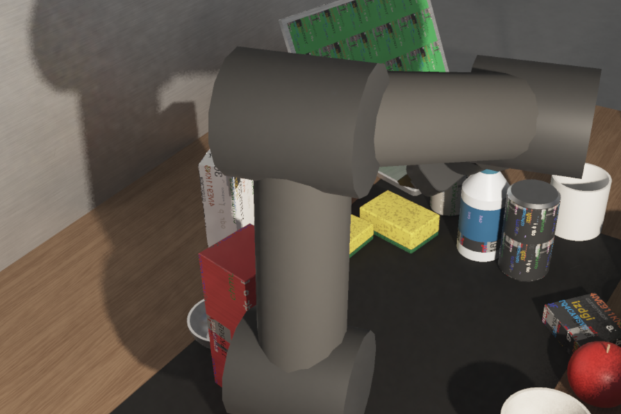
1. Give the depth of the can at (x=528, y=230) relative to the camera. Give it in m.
1.024m
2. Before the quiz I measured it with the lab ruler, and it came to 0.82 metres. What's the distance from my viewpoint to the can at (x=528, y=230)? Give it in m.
0.82m
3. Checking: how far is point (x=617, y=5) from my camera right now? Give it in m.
3.48m
